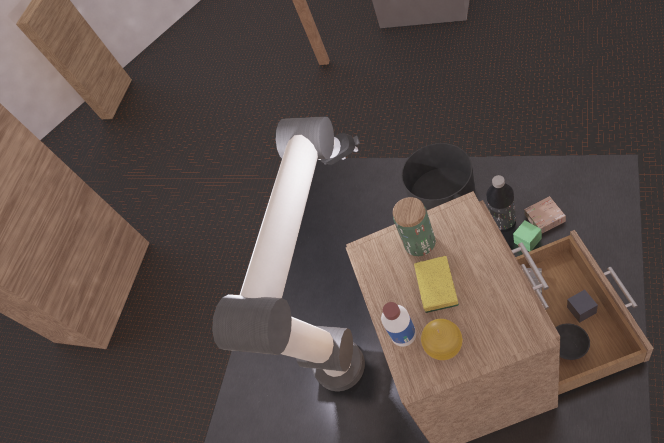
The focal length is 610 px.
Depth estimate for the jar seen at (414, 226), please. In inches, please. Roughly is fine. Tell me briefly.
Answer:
It's 46 inches away.
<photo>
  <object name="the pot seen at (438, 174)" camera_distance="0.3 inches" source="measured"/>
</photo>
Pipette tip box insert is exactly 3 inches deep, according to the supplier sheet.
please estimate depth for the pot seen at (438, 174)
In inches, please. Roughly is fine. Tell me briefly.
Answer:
About 72 inches, going by the photo. Is 0.3 inches a typo?
